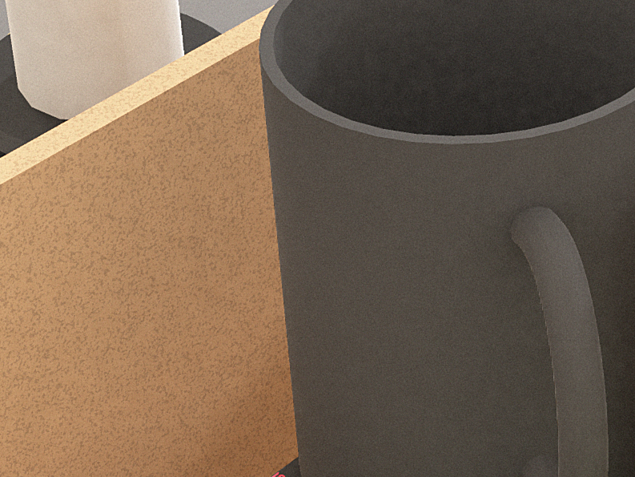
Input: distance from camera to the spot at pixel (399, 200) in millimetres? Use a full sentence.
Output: The camera sees the spot at pixel (399, 200) at a depth of 599mm.
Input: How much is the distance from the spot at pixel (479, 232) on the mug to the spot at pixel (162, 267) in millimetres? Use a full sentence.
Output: The distance from the spot at pixel (479, 232) on the mug to the spot at pixel (162, 267) is 140mm.
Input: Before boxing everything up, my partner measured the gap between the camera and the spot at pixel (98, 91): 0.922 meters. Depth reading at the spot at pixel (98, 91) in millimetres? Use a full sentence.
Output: The z-distance from the camera to the spot at pixel (98, 91) is 922mm.
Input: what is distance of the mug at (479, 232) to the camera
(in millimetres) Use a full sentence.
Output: Along the camera's viewing axis, the mug at (479, 232) is 599mm out.
